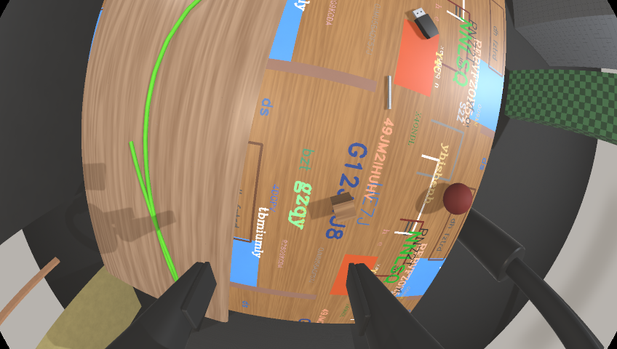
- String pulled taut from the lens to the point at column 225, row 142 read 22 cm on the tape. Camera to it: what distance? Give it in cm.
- 22 cm
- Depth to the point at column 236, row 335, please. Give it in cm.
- 48.9 cm
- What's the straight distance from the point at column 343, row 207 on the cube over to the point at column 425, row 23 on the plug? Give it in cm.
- 23.1 cm
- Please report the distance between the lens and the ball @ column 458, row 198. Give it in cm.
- 21.4 cm
